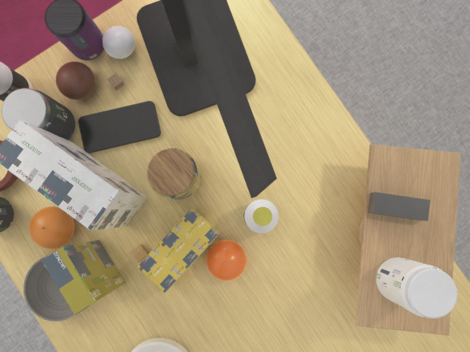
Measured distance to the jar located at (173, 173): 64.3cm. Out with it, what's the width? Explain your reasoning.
Distance = 64.3 cm (from the question)
Edge pixels: (153, 189), (193, 159)
Span in pixels = sqrt((193 - 153)^2 + (189 - 159)^2) = 50 px
Focal length: about 470 px
Real span = distance * span in pixels / focal length = 64.3 * 50 / 470 = 6.8 cm
